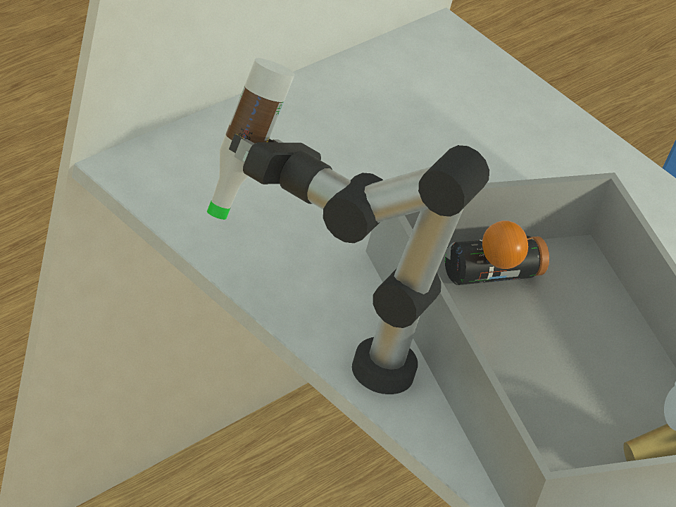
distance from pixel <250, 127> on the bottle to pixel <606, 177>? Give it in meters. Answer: approx. 0.67 m
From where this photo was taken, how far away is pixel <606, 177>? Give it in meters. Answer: approx. 3.89 m
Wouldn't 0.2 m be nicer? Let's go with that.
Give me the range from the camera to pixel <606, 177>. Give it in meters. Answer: approx. 3.89 m
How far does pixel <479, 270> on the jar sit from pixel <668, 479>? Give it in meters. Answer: approx. 0.49 m
